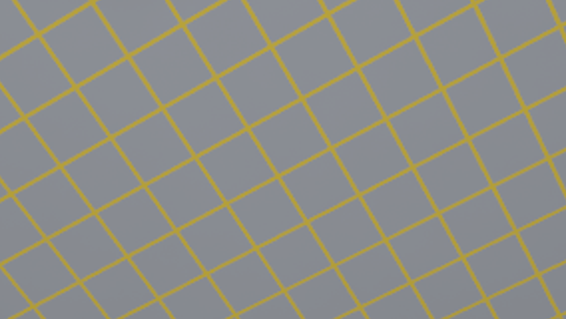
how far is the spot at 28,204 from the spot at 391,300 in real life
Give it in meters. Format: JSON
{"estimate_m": 0.143}

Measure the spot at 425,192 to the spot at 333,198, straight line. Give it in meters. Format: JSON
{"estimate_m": 0.034}

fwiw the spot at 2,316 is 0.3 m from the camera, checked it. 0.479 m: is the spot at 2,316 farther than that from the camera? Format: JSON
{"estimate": false}

